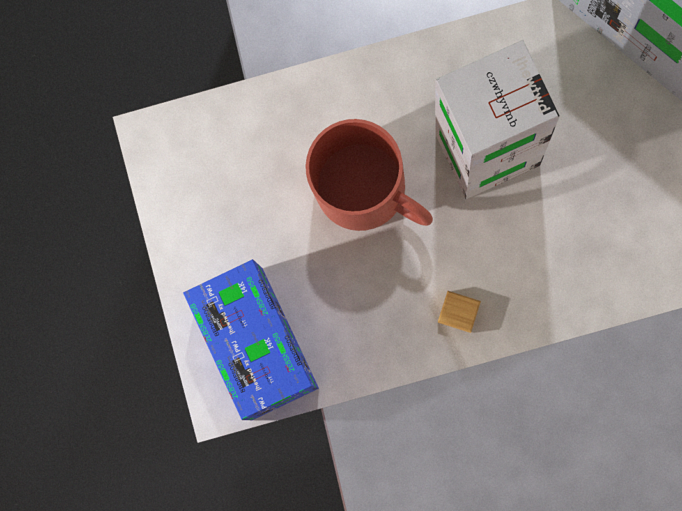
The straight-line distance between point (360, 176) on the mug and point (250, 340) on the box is 0.19 m.
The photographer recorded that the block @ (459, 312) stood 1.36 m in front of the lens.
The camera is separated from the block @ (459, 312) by 1.36 m.
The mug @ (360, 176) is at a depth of 1.39 m.
